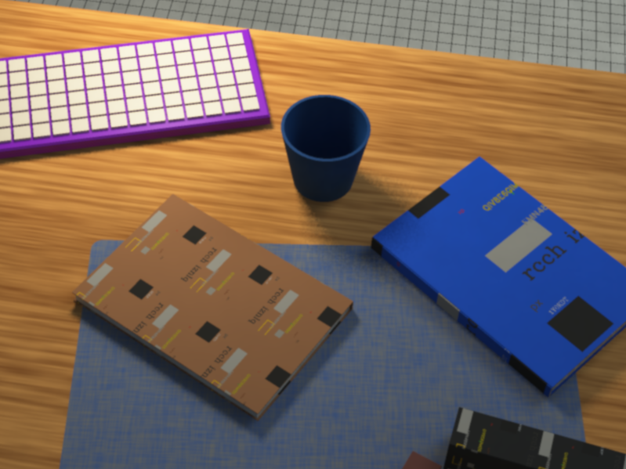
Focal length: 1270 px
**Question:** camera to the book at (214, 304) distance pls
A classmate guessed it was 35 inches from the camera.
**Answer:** approximately 44.7 inches

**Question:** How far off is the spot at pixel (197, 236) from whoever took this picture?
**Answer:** approximately 46.5 inches

